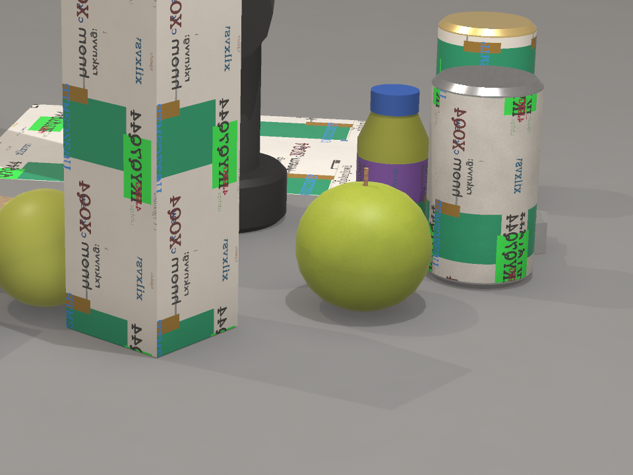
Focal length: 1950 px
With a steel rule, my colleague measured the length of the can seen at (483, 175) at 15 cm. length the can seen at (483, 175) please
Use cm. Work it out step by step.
Physical span ≈ 15.0 cm (as stated)
There's nothing to calculate: the length is 15.0 cm.
